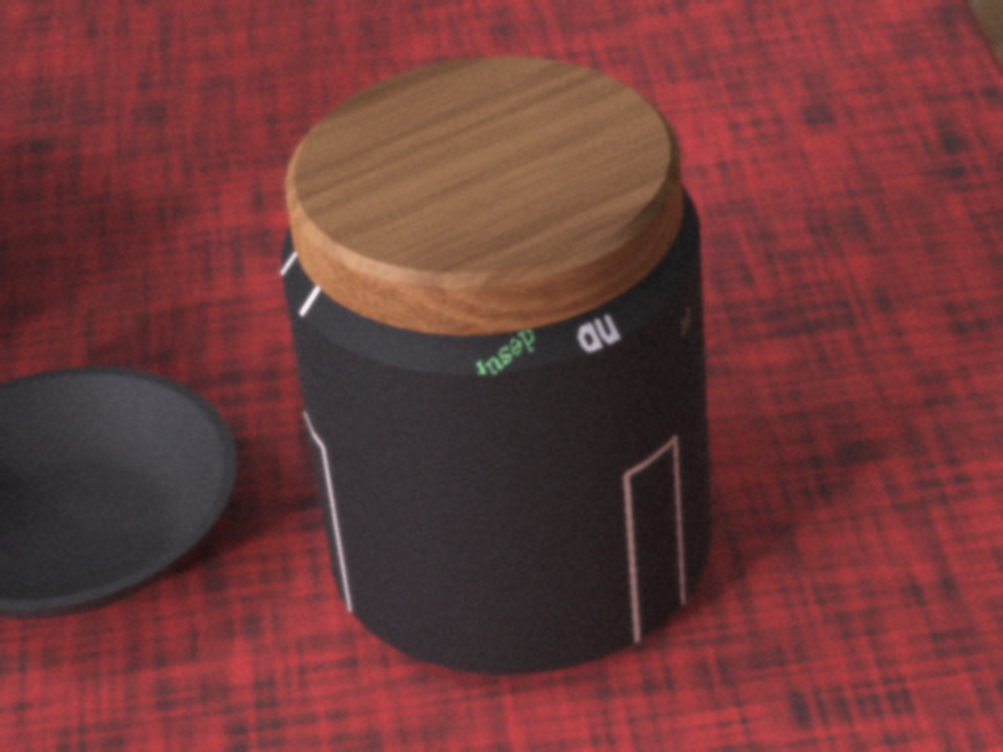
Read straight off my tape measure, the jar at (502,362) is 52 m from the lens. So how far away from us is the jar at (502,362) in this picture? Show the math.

52 m can't be right, so I'll go by the picture.
True size ≈ 8.3 cm
Edges: (297, 373), (705, 358)
Size in pixels = √((705 − 297)² + (373 − 358)²) = 408 px
Focal length ≈ 2570 px
Distance from the camera = focal length × true size ÷ size in pixels = 2570 × 8.3 ÷ 408 = 52.3 cm
